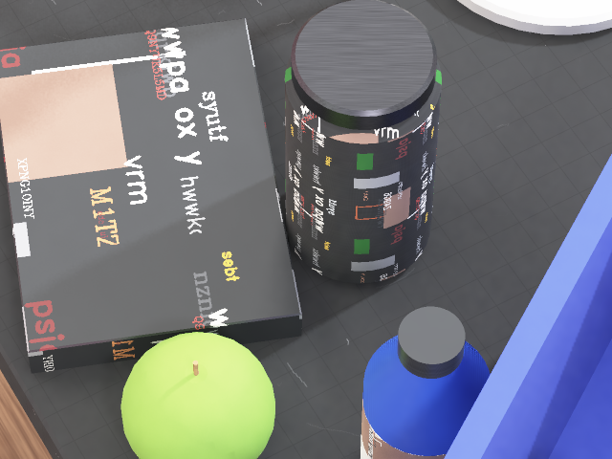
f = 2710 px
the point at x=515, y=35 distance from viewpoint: 1.48 m
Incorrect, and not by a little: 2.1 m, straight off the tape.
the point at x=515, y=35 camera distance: 2.1 m
